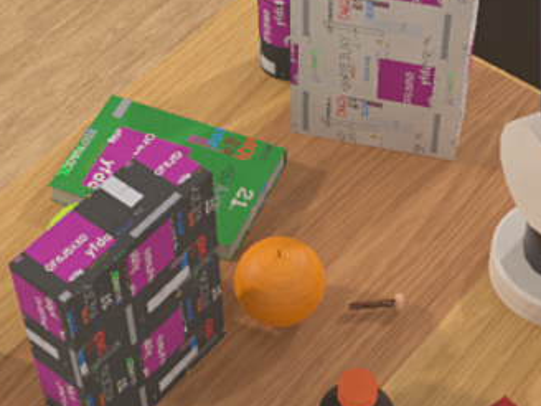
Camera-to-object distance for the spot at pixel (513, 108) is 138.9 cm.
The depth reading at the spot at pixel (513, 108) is 138.9 cm.
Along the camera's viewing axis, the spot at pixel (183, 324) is 114 cm out.
